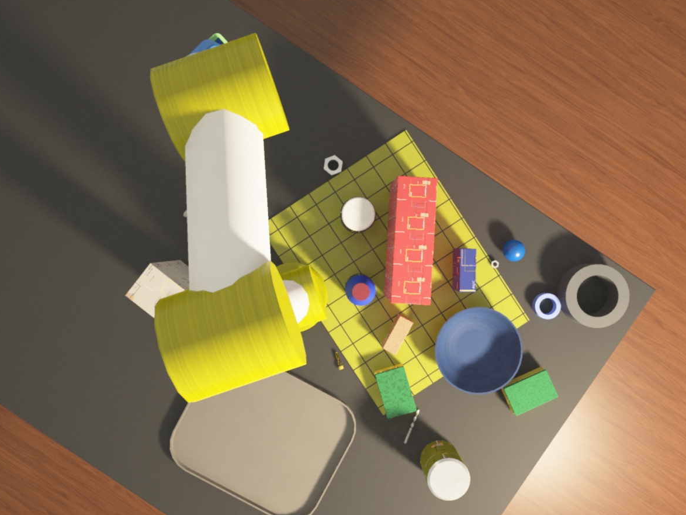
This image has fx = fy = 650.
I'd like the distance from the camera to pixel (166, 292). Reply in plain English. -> It's about 103.2 cm away.
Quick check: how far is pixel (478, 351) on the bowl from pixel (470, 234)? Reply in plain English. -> Roughly 22 cm.
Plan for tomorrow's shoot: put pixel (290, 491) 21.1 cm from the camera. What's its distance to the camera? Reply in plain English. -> That's 123 cm.
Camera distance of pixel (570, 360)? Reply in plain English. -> Maybe 122.9 cm.
